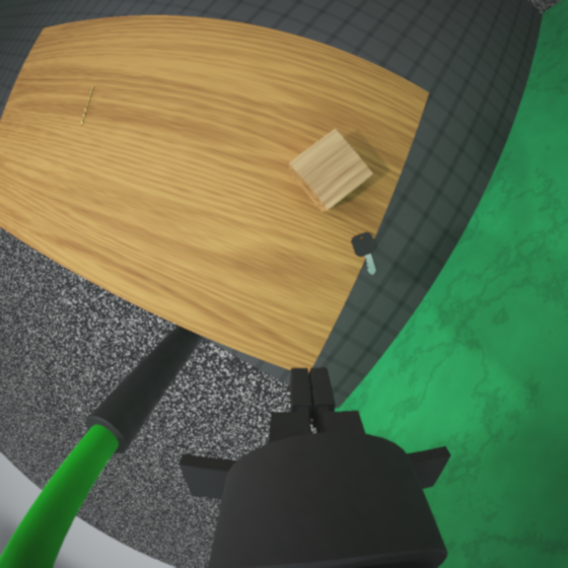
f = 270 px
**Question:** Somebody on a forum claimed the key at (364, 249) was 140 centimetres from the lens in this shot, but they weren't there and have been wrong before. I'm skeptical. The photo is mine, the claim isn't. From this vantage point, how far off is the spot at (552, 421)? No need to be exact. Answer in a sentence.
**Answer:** I'd say 9 centimetres.

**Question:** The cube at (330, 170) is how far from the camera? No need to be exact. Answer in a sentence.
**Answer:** It's about 22 centimetres away.

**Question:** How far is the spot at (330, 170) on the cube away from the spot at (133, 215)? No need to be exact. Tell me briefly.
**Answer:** Roughly 23 centimetres in a straight line.

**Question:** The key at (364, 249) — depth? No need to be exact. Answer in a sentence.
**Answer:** It's 28 centimetres away.

